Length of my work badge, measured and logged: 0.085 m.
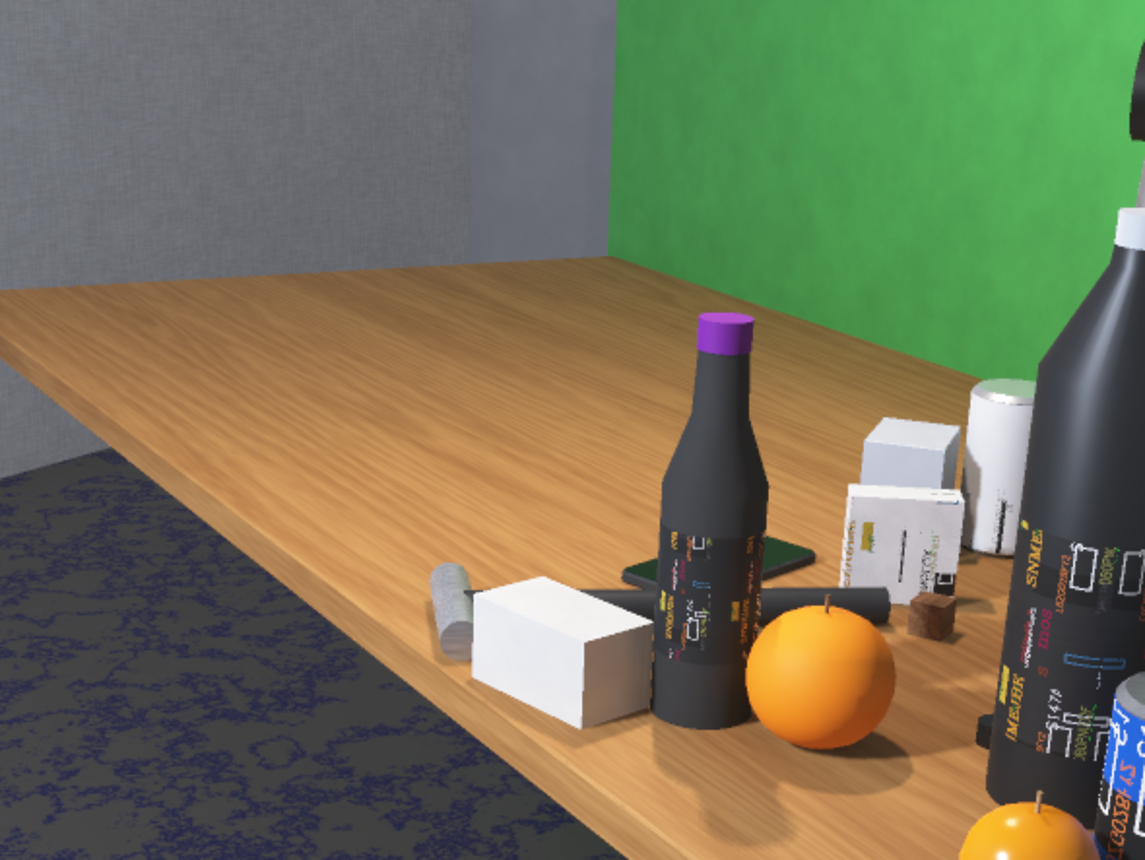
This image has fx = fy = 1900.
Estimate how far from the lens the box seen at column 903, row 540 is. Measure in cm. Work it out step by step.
True size: about 7.6 cm
Edges: (845, 539), (957, 550)
Size in pixels = sqrt((957 - 845)^2 + (550 - 539)^2) = 113 px
Distance from the camera = focal length * true size / size in pixels = 1900 * 7.6 / 113 = 127.8 cm
